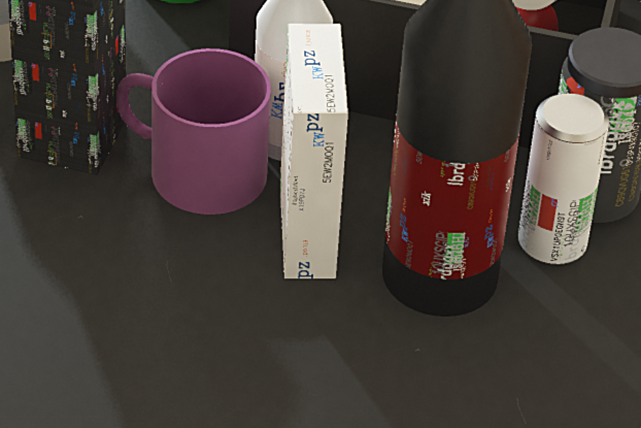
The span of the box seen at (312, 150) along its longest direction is 19cm.
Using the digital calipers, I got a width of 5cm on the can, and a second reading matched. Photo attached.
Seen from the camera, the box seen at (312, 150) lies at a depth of 148cm.
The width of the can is 5cm.
